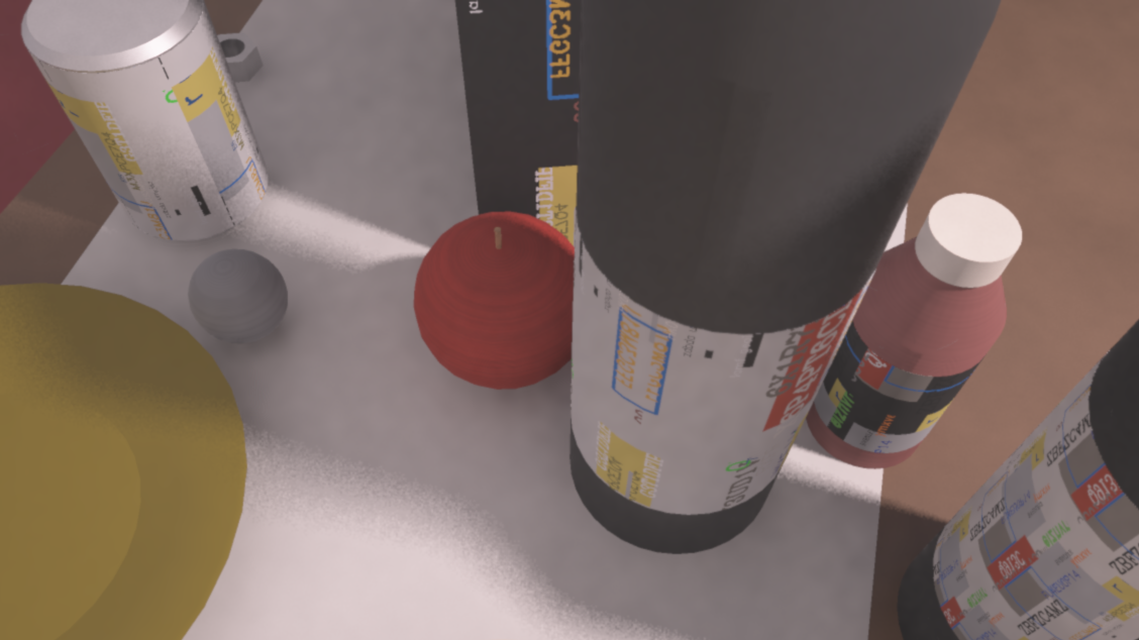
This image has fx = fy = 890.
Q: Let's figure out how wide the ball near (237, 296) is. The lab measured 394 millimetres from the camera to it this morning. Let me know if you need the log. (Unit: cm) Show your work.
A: Distance from the camera = 39.4 cm (given)
Opposite edges: (188, 296), (287, 296)
Apparent size = 287 - 188 = 99 px
Actual size = distance from the camera * apparent size / focal length = 39.4 * 99 / 890 = 4.4 cm
